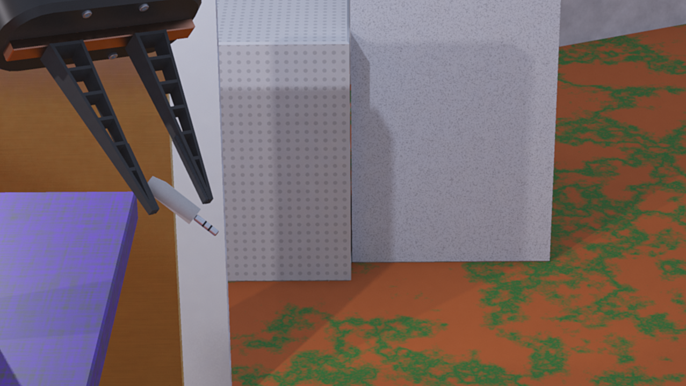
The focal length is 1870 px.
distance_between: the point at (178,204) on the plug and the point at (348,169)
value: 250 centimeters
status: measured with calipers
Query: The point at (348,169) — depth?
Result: 341.9 centimeters
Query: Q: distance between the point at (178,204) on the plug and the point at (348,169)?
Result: 250 centimeters
